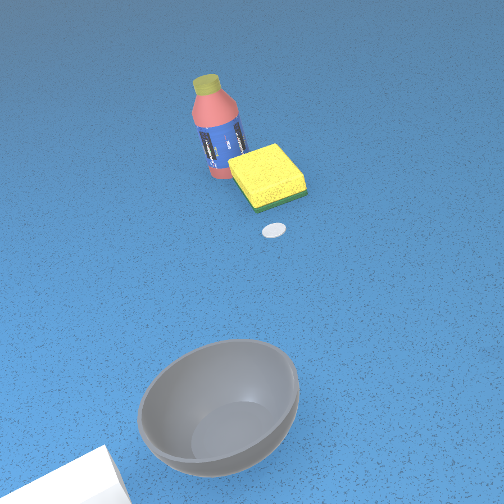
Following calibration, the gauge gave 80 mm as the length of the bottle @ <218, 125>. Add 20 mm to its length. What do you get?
100 mm

